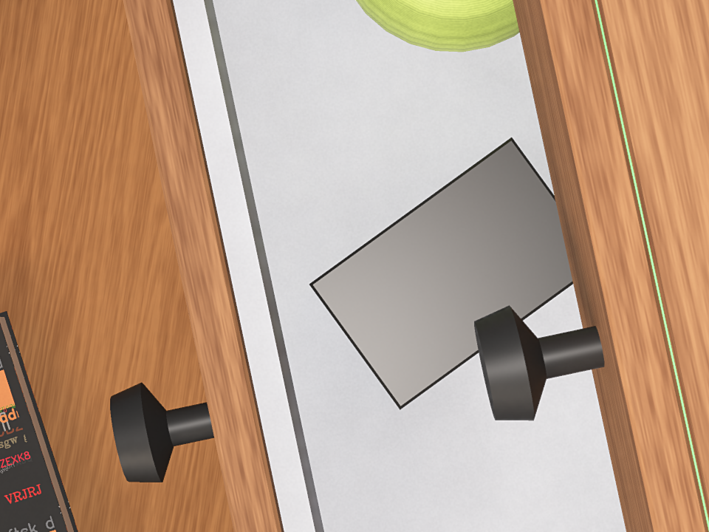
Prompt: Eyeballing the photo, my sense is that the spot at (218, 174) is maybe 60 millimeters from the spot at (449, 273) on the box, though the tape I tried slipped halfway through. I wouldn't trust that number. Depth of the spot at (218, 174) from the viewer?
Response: 592 millimeters

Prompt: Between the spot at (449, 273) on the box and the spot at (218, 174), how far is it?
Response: 71 millimeters

